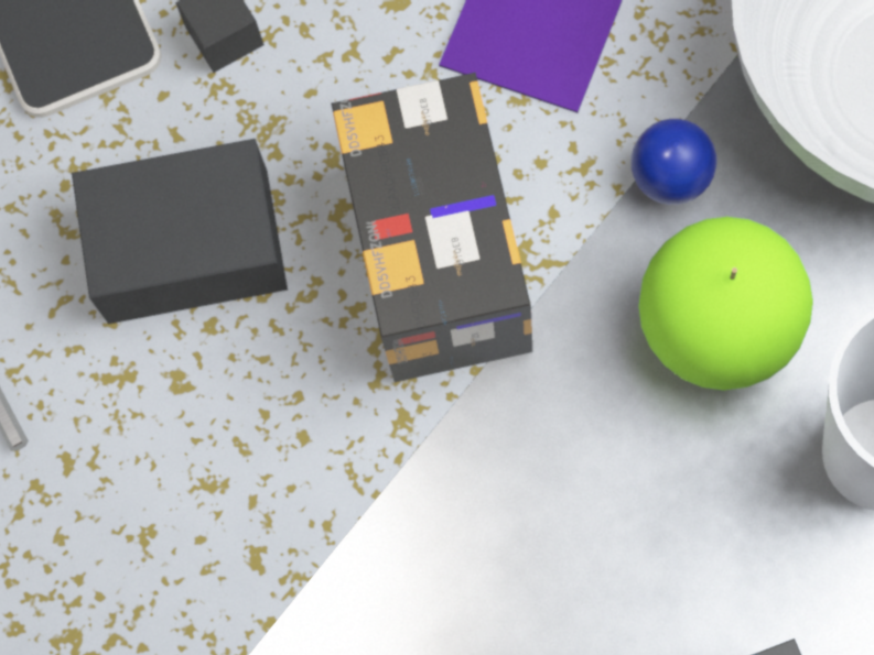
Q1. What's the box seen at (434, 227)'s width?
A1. The box seen at (434, 227) has a width of 2.6 inches.

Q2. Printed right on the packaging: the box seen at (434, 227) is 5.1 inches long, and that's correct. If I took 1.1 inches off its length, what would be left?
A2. That would be 4 inches.

